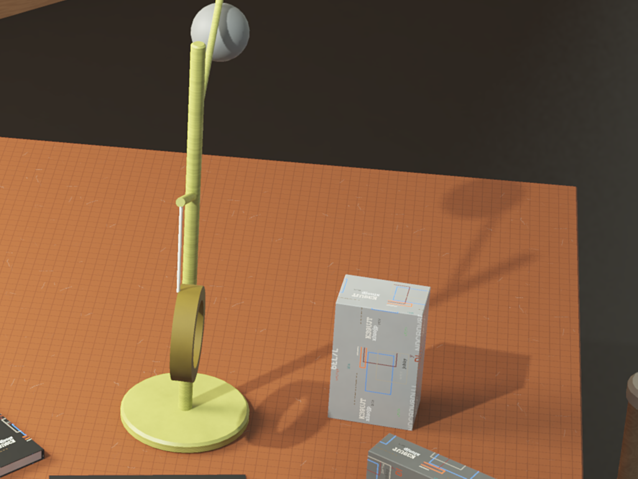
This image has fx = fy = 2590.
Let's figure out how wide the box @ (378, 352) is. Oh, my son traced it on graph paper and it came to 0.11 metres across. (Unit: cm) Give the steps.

Actual size: about 11.0 cm (as stated)
Answer: 11.0 cm
